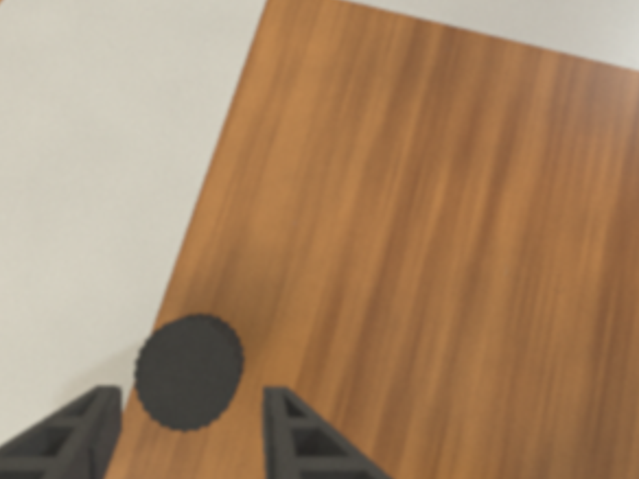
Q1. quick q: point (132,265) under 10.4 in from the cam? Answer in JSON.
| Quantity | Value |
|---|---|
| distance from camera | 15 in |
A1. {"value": false}

